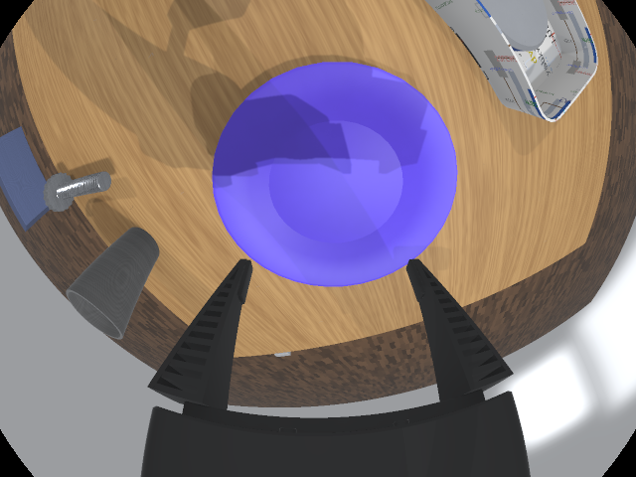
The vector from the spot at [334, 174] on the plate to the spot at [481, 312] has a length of 95 in.
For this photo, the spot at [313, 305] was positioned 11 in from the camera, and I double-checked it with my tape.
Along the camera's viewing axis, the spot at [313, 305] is 11 in out.
